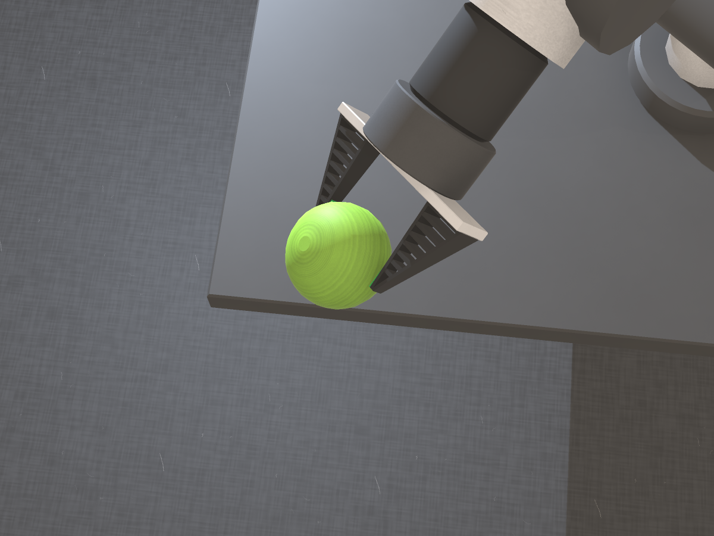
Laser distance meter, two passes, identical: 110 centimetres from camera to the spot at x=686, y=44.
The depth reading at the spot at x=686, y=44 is 110 centimetres.
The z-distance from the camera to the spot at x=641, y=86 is 117.6 centimetres.
